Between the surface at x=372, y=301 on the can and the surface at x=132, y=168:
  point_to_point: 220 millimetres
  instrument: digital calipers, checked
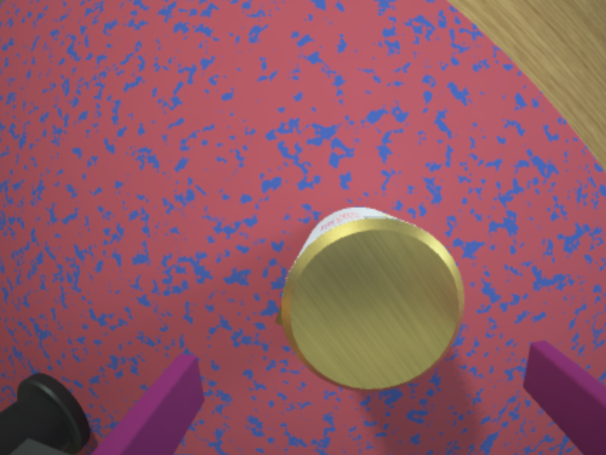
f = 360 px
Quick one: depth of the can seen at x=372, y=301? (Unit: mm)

141 millimetres from the camera.

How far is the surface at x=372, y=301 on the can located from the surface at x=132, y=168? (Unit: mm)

220 millimetres, going by the figure you gave.

